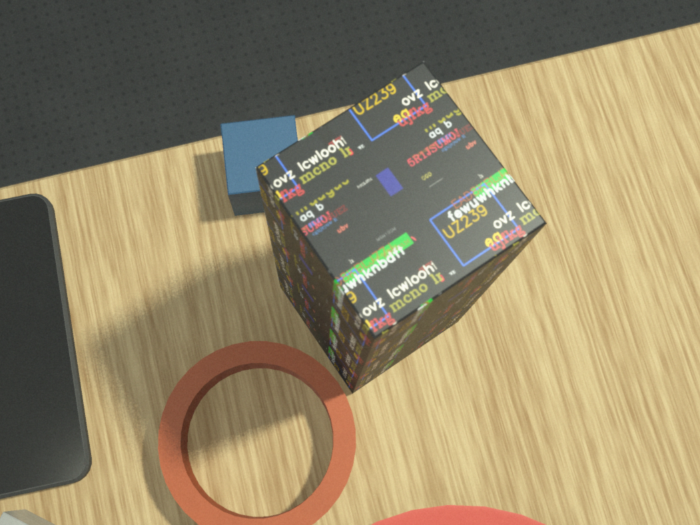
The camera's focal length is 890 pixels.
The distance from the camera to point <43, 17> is 127.5 centimetres.
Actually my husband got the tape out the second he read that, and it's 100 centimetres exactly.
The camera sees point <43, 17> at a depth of 100 centimetres.
